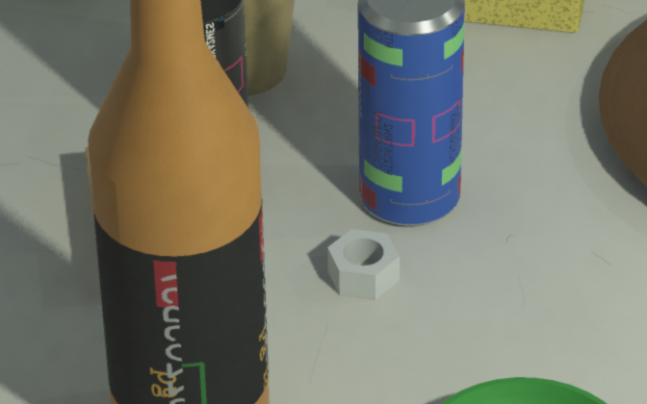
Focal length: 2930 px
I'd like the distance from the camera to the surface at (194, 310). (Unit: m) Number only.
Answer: 1.31
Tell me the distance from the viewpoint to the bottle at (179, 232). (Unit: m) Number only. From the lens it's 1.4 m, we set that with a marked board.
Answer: 1.4
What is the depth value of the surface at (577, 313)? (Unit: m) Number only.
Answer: 1.62
